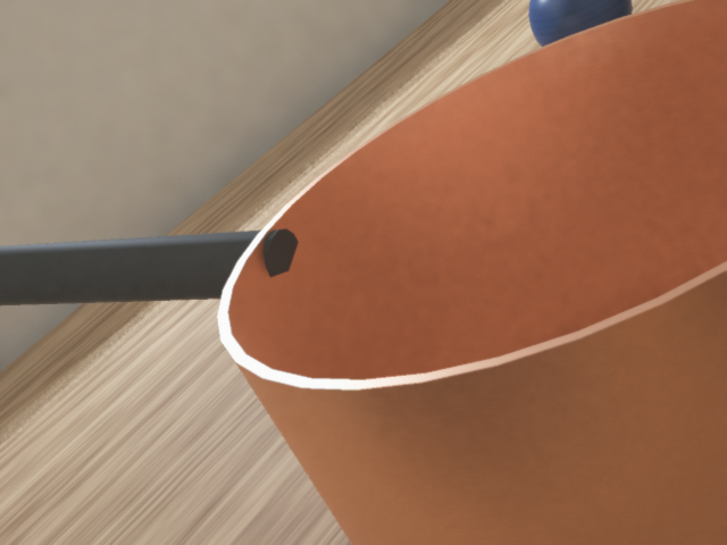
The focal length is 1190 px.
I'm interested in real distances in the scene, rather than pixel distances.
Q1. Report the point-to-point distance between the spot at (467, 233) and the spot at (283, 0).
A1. 22.5 inches

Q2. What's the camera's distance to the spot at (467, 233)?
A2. 16.8 inches

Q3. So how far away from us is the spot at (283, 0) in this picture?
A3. 37.4 inches

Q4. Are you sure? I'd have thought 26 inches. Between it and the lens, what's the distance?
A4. 37.4 inches

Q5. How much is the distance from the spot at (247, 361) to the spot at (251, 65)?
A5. 25.9 inches

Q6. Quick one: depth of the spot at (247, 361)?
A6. 11.6 inches

